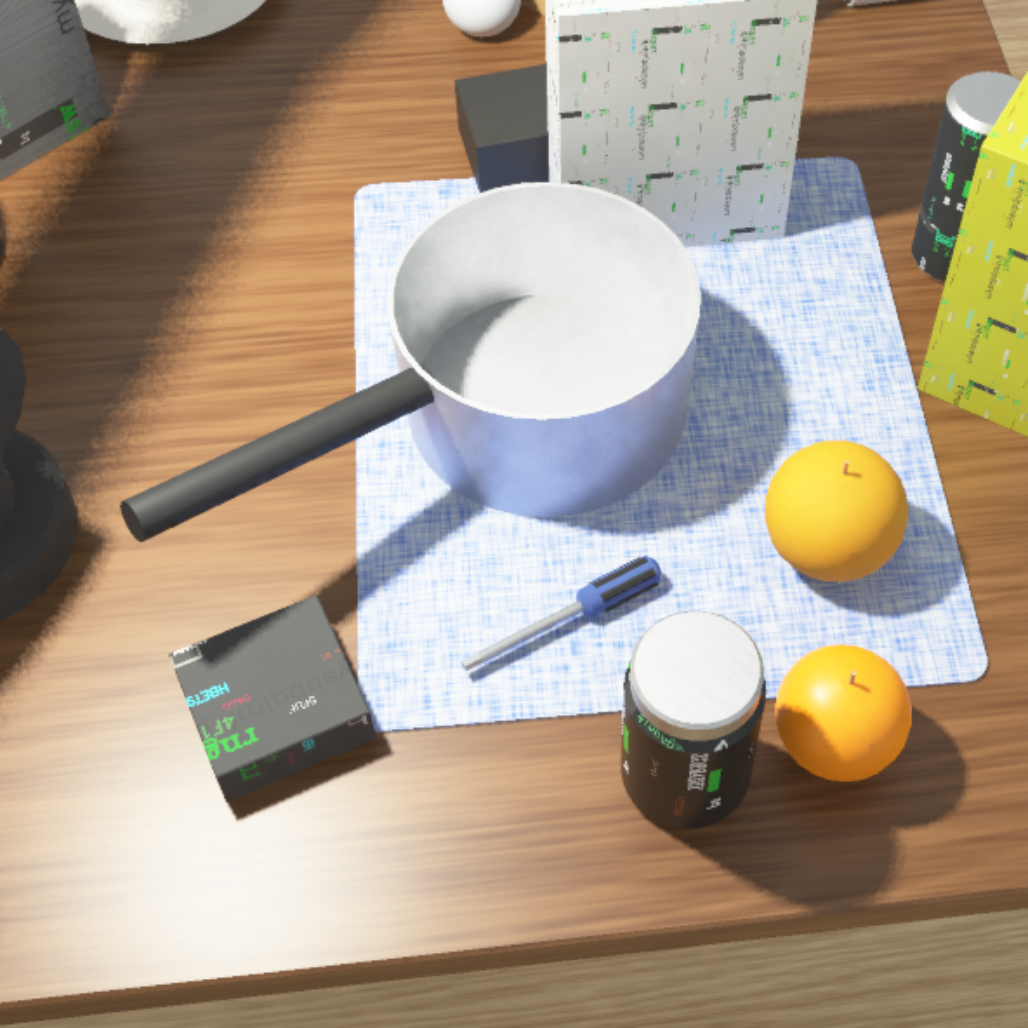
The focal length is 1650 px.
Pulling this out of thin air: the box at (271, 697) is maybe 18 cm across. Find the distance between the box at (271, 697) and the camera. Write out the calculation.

Actual span ~ 7.8 cm
Opposite edges: (197, 728), (347, 668)
Span in pixels = sqrt((347 - 197)**2 + (728 - 668)**2) = 162 px
Distance = focal length * actual span / span in pixels = 1650 * 7.8 / 162 = 79.4 cm
